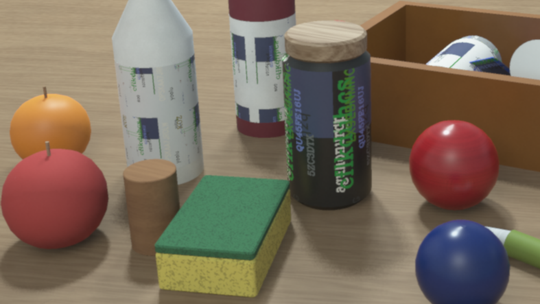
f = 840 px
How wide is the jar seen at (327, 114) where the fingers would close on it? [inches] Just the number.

2.5

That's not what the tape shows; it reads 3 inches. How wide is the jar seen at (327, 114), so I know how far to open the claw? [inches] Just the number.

3

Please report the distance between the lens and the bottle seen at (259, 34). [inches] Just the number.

34.7

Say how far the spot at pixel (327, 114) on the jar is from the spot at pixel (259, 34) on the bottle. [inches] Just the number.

7.4

